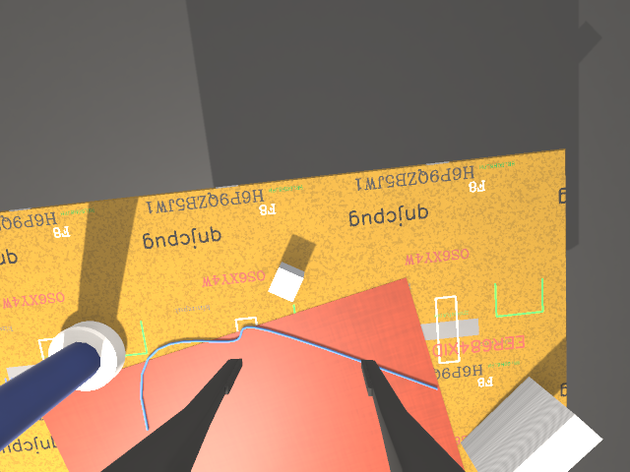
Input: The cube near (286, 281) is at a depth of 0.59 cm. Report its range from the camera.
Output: It looks closer to 36.1 cm, so I'd double-check that 0.59 cm.
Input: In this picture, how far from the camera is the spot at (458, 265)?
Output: 39.3 cm.
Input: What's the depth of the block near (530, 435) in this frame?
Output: 36.1 cm.
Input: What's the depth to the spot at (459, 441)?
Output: 42.4 cm.
